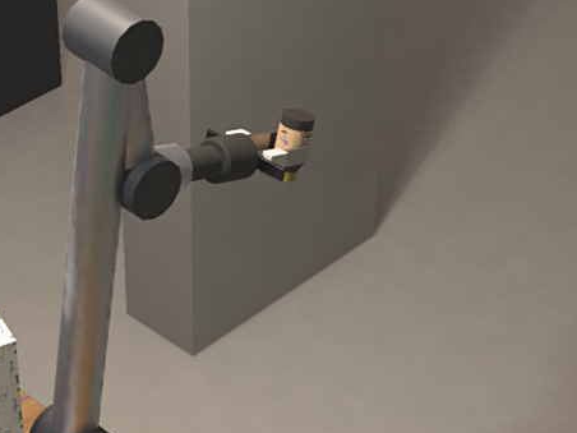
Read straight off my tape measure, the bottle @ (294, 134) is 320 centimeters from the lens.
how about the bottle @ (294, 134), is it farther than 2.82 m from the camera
Yes
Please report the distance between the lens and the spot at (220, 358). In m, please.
Roughly 4.93 m
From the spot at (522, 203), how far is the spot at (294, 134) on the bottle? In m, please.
Roughly 2.42 m
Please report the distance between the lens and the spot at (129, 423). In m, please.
Roughly 4.72 m
